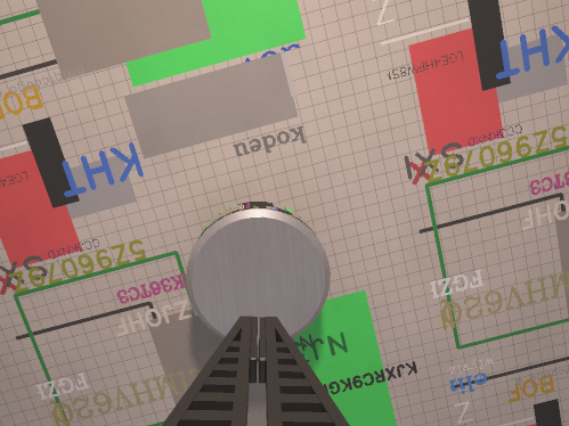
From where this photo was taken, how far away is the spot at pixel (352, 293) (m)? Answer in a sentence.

The camera sees the spot at pixel (352, 293) at a depth of 0.256 m.

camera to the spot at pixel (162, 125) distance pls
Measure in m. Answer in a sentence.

The depth of the spot at pixel (162, 125) is 0.223 m.

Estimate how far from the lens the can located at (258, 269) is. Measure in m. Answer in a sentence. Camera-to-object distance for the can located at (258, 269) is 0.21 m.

In camera coordinates, the can located at (258, 269) has a depth of 0.21 m.

